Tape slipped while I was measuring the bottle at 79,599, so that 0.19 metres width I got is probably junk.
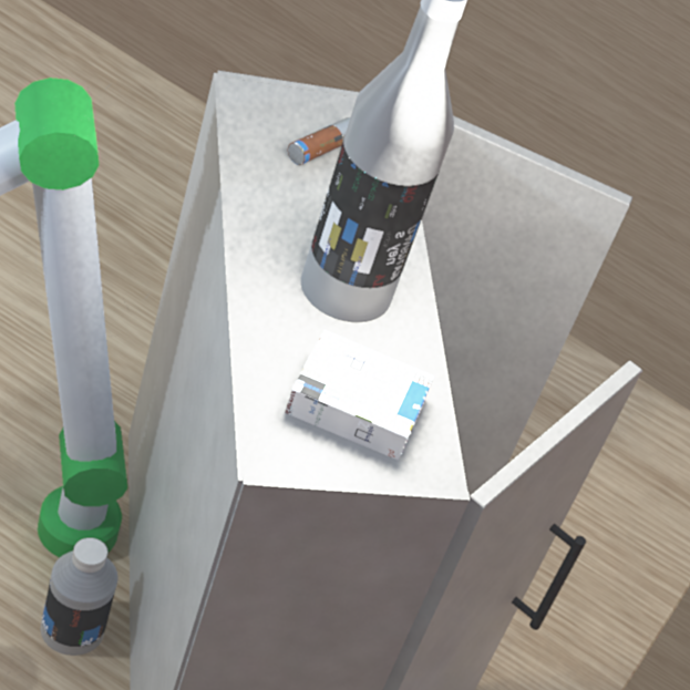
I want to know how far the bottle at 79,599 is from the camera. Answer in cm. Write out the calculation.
Actual size ≈ 5.9 cm
Edges: (48, 589), (111, 604)
Apparent size = √((111 - 48)² + (604 - 589)²) = 65 px
Focal length ≈ 1740 px
Depth = focal length · actual size / apparent size = 1740 · 5.9 / 65 = 157.9 cm
